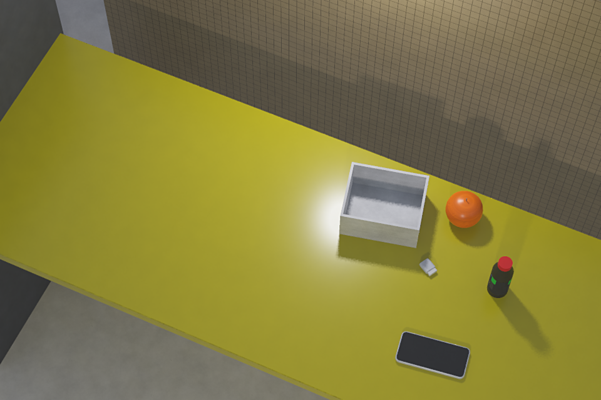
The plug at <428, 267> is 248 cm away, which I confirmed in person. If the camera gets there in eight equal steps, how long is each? That comes to 31 cm.
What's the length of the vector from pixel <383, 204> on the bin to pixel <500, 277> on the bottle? Going straight from pixel <383, 204> on the bin to pixel <500, 277> on the bottle covers 29 cm.
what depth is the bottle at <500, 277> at Relative to the camera, the bottle at <500, 277> sits at a depth of 239 cm.
